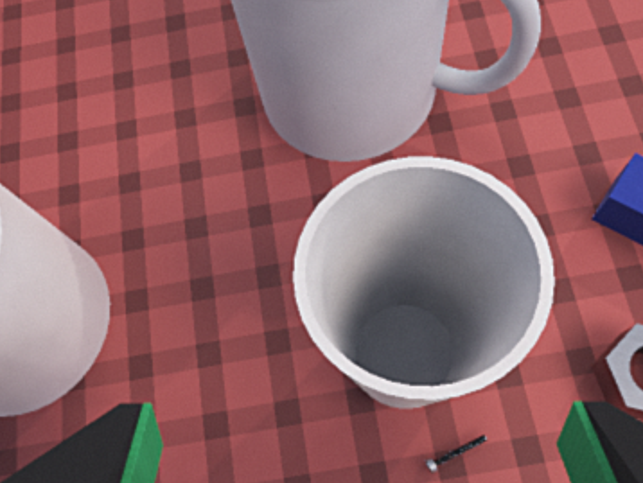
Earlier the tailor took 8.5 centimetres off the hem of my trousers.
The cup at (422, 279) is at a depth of 22.4 centimetres.
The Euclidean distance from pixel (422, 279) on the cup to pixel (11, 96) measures 24 centimetres.
